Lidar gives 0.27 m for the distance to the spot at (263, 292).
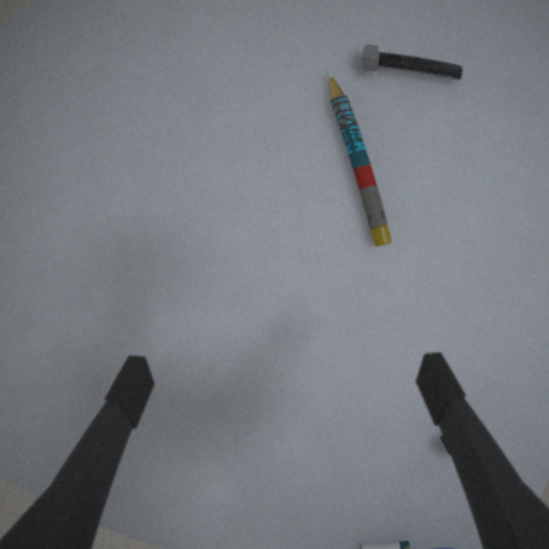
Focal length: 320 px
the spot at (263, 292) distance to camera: 0.27 m
